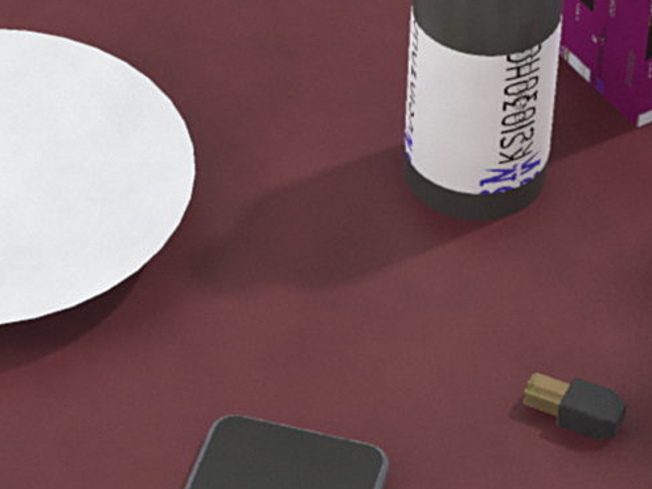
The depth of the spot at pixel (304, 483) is 1.06 meters.
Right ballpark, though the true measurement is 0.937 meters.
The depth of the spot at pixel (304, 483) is 0.937 meters.
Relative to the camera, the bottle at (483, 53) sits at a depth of 0.985 meters.
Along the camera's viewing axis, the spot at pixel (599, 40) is 1.076 meters out.
